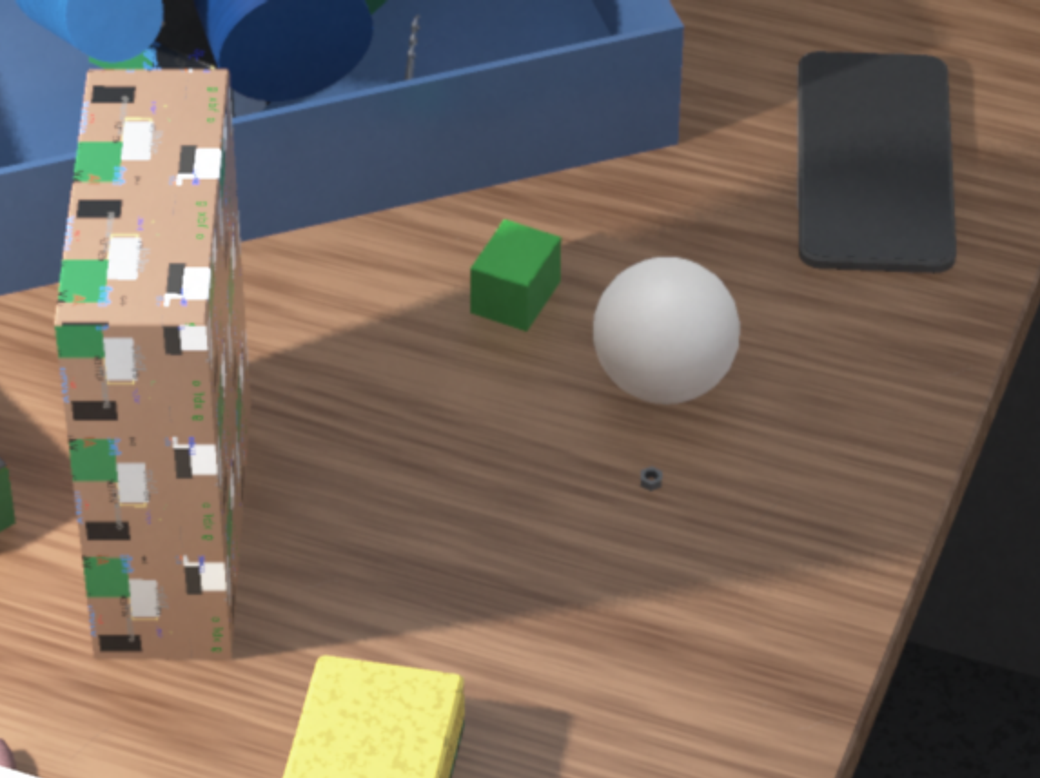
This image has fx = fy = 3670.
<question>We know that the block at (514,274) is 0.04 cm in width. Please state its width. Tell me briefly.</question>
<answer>It looks closer to 0.04 m, so I'd double-check that 0.04 cm.</answer>
